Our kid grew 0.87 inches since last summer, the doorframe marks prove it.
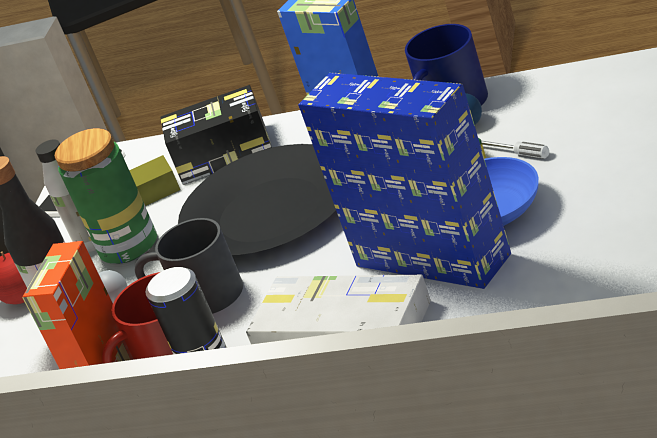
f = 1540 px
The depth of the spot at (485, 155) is 71.1 inches.
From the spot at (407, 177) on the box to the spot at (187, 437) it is 17.8 inches.
